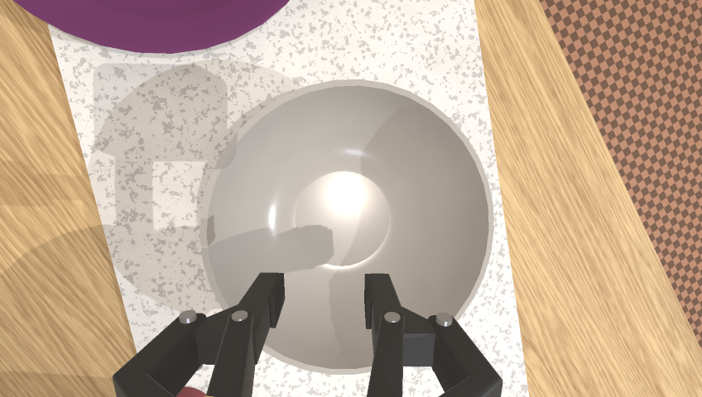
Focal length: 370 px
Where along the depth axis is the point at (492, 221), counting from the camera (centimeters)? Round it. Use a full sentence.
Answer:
The z-distance from the camera to the point at (492, 221) is 19 centimeters.
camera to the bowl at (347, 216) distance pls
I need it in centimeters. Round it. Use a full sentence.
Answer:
Measured from the camera, the bowl at (347, 216) is 22 centimeters away.
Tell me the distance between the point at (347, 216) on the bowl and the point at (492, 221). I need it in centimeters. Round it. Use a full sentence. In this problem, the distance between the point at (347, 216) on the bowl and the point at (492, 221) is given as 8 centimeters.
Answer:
As the crow flies, the point at (347, 216) on the bowl to the point at (492, 221) is 8 centimeters.
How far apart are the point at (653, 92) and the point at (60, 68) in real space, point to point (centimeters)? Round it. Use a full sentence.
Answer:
The 3D distance between the point at (653, 92) and the point at (60, 68) comes to 148 centimeters.
